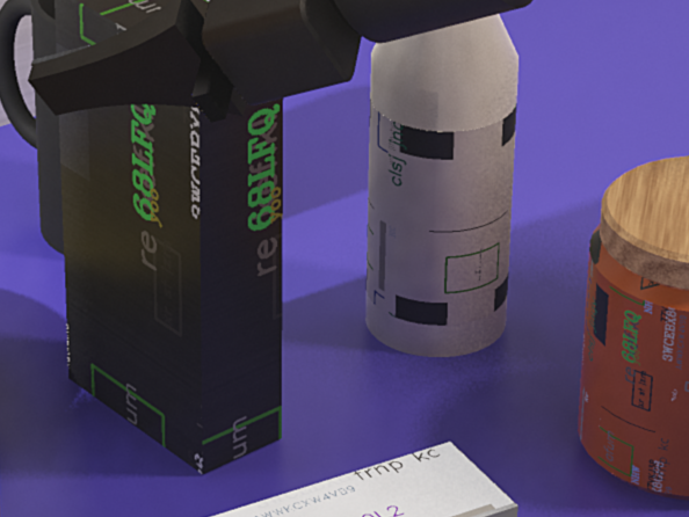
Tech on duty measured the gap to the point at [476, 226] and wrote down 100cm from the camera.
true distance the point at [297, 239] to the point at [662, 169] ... 17.9cm
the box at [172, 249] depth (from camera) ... 93.1cm
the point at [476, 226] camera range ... 100cm
